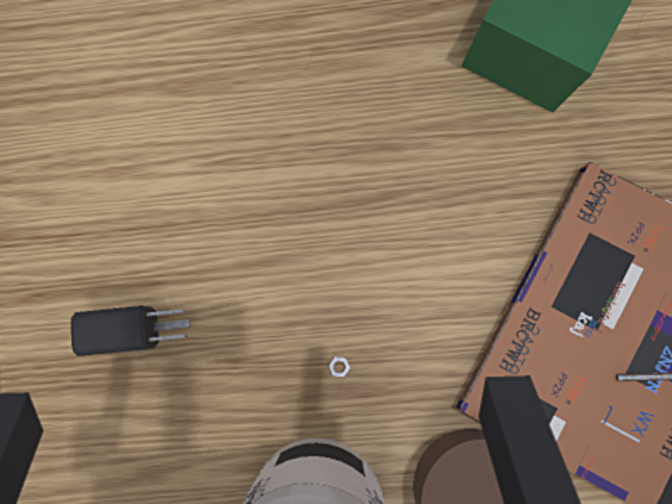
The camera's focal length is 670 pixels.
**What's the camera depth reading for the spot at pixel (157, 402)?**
349 mm.

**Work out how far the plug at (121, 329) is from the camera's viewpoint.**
326 mm.

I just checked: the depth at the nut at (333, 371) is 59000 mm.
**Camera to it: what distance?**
It looks closer to 346 mm, so I'd double-check that 59000 mm.

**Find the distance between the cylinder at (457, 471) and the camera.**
313 mm.

